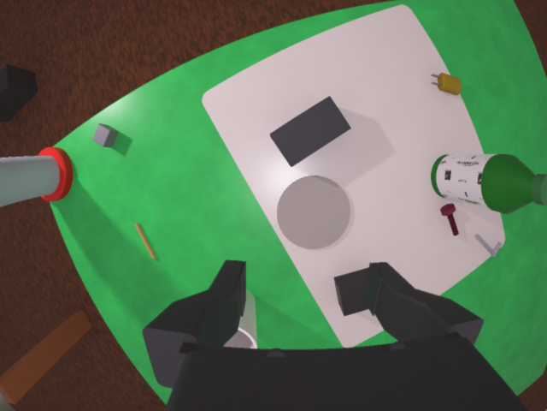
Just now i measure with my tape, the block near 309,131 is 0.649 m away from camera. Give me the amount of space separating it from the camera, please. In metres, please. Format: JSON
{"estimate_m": 0.649}
